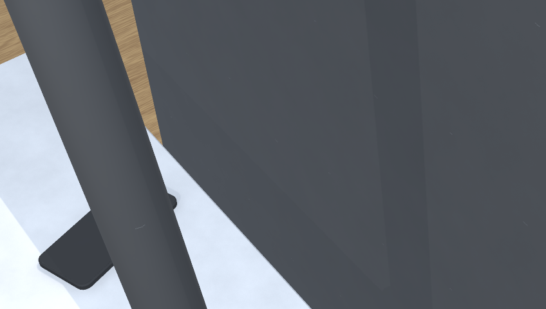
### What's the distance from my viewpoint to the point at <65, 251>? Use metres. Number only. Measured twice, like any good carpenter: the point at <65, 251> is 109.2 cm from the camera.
1.092

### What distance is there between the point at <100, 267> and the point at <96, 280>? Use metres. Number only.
0.012

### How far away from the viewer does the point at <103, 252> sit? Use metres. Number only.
1.087

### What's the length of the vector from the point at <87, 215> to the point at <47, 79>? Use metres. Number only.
0.606

